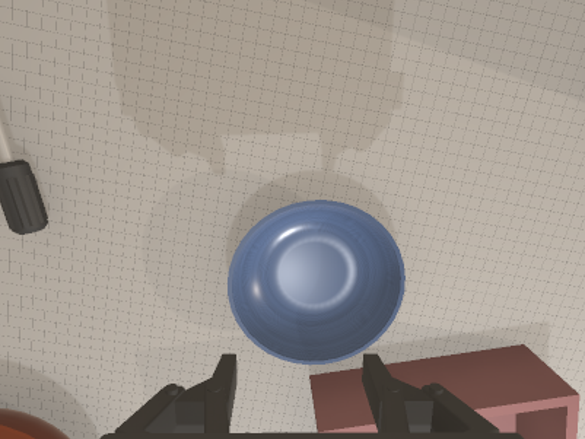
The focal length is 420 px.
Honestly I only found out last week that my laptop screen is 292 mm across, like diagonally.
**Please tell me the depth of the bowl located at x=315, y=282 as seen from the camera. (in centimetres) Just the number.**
30.5

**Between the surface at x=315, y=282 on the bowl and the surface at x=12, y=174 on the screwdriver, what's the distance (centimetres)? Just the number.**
21.1

